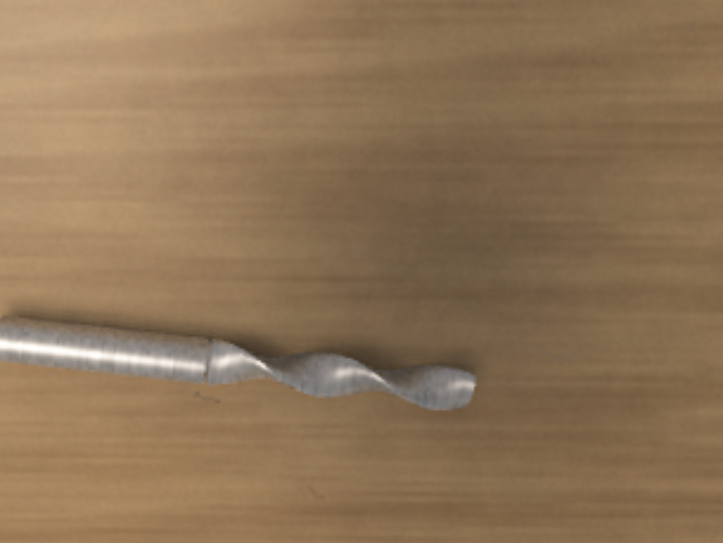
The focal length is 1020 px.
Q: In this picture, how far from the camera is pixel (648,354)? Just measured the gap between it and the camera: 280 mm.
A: It's 280 mm away.
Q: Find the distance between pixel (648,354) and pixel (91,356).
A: It comes to 145 mm.
